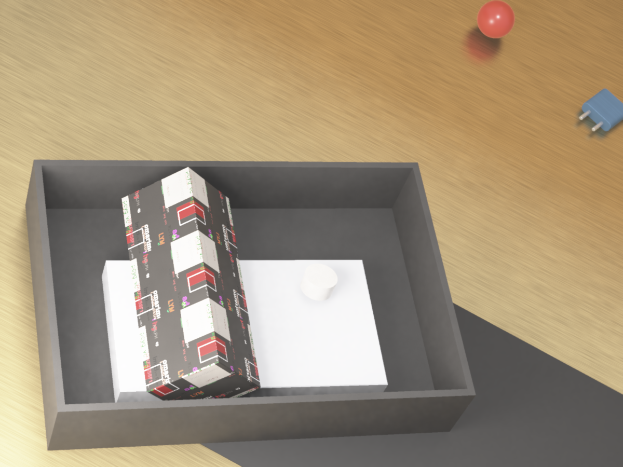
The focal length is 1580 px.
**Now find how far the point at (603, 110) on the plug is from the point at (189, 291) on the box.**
0.6 meters

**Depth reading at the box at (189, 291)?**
1.41 meters

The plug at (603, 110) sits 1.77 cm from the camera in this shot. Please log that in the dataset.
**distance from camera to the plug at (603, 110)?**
That 1.77 cm doesn't fit this picture. I'd estimate 1.77 meters.

